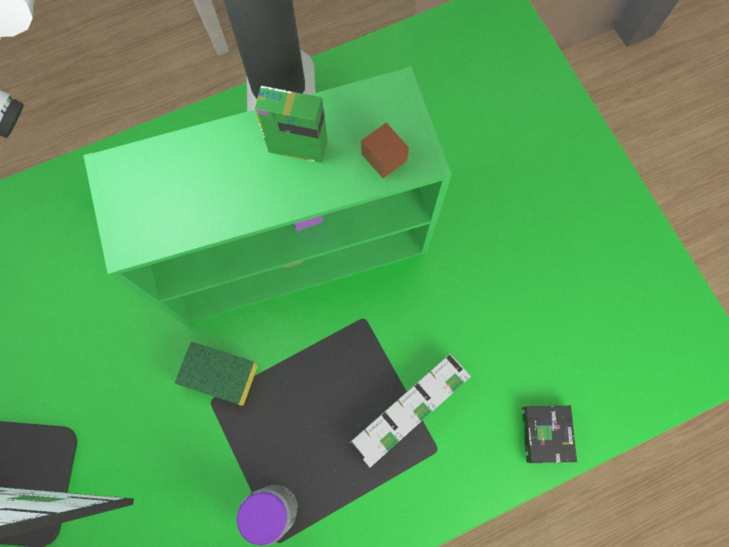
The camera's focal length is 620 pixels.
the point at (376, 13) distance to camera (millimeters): 2180
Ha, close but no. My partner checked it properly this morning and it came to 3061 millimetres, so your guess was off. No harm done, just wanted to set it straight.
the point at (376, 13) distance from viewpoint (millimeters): 3061
